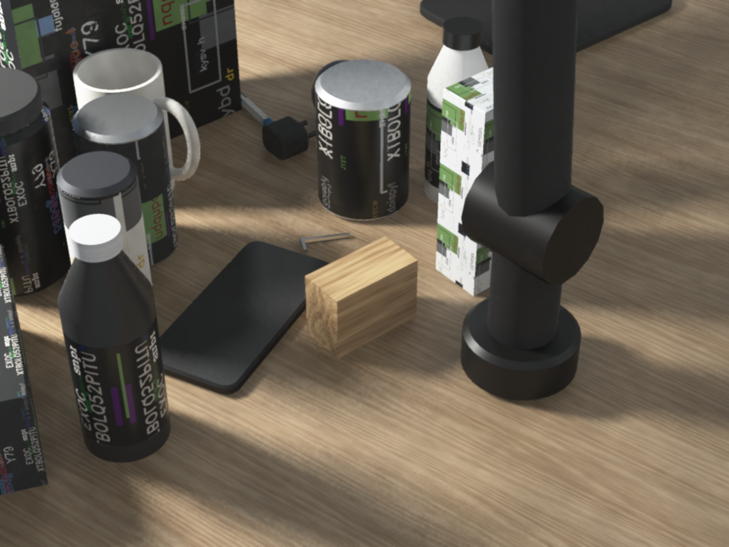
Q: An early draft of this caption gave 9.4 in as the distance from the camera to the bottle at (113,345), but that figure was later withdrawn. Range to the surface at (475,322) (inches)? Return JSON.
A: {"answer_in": 35.4}
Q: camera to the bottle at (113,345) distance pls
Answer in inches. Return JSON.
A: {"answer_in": 30.8}
